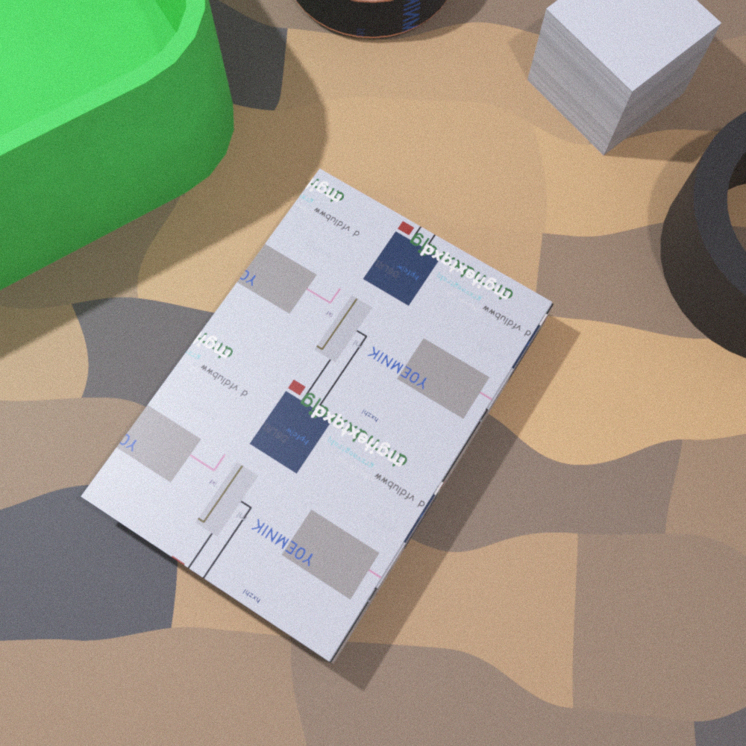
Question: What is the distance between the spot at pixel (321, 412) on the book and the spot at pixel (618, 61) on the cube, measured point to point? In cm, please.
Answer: 19.3 cm

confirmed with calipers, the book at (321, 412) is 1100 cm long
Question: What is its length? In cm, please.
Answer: About 17.1 cm, going by the photo. Is 1100 cm a typo?

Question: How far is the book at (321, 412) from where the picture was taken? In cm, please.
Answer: 40 cm

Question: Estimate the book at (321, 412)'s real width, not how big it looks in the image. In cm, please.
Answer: 11.8 cm

